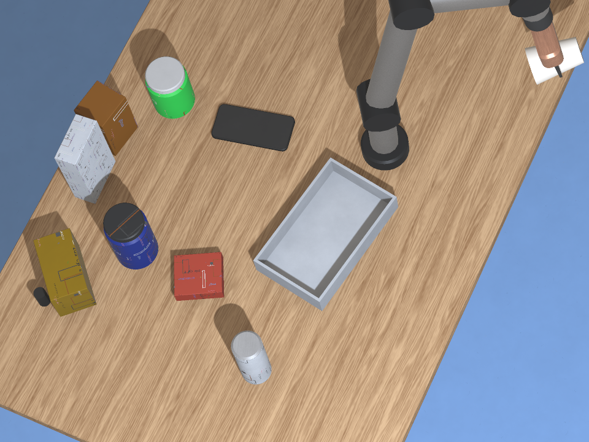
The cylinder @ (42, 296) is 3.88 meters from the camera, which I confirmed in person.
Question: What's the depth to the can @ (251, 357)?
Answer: 3.66 meters

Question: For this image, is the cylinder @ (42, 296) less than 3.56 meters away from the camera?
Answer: no

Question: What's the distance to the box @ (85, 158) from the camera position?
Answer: 3.87 meters

